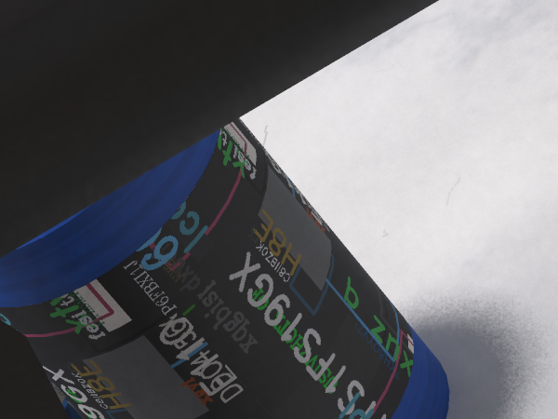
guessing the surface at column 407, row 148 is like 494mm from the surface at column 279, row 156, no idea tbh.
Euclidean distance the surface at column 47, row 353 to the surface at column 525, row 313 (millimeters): 115
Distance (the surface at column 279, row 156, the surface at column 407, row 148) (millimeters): 44
